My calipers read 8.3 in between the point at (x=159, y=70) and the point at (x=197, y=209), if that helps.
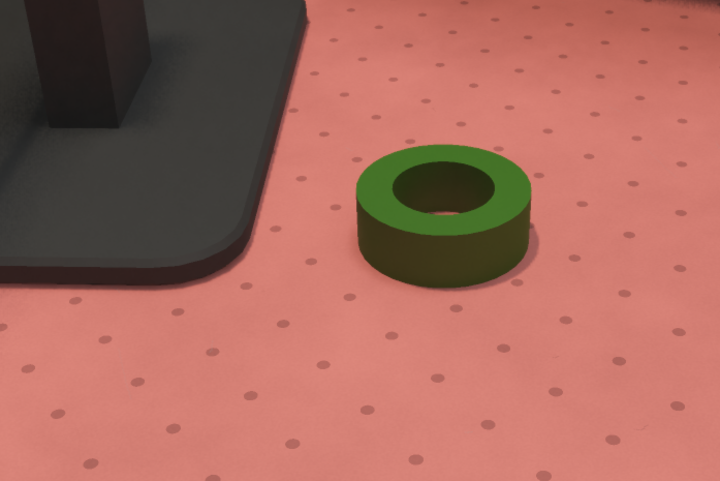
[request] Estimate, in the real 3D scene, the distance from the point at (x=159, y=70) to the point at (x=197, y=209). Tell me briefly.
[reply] It comes to 8.3 in.
